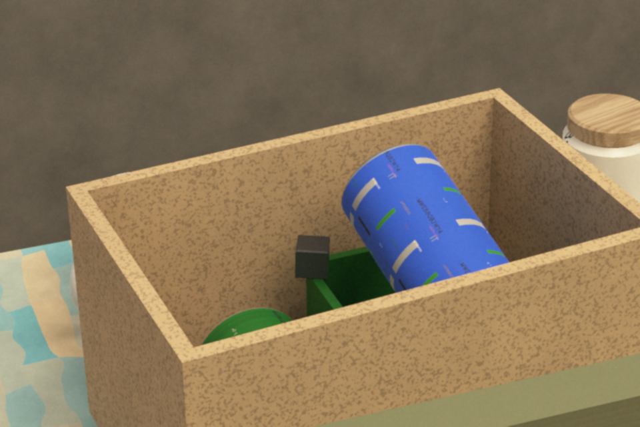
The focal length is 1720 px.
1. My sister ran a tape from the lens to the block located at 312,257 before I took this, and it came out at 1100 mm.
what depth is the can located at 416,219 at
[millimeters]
The camera is 1028 mm from the can located at 416,219.
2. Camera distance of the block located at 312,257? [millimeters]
That's 1100 mm.
